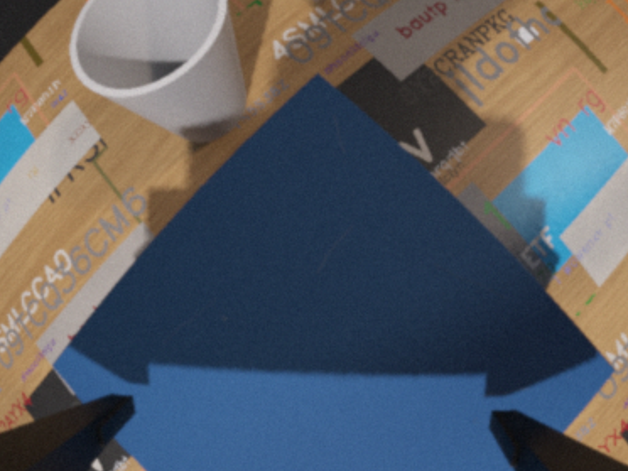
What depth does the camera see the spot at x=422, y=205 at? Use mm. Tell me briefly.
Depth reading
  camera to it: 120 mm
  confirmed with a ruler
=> The spot at x=422, y=205 is at a depth of 120 mm.
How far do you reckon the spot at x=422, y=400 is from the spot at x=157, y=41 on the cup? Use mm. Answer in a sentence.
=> The vector from the spot at x=157, y=41 on the cup to the spot at x=422, y=400 has a length of 175 mm.
